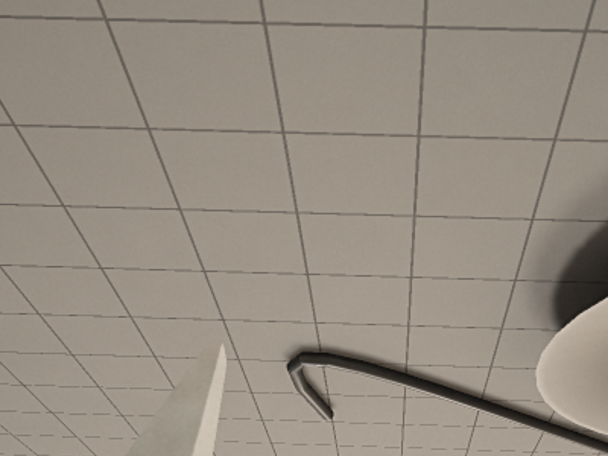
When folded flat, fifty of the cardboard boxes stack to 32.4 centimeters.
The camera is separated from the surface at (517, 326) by 24 centimeters.
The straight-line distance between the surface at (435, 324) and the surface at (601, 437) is 13 centimeters.
